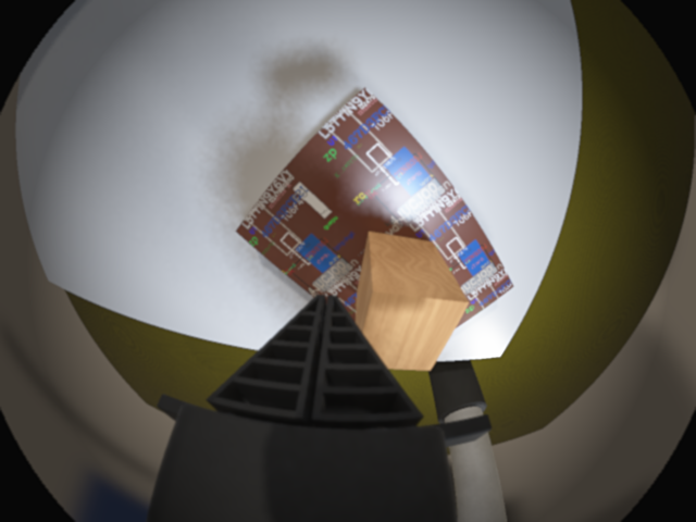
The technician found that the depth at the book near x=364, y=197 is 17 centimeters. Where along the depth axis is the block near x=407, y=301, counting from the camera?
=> 11.6 centimeters
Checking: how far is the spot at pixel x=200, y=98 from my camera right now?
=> 15.2 centimeters
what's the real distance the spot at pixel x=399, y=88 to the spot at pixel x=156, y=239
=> 31.6 centimeters
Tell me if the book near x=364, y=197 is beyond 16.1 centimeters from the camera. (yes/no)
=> yes
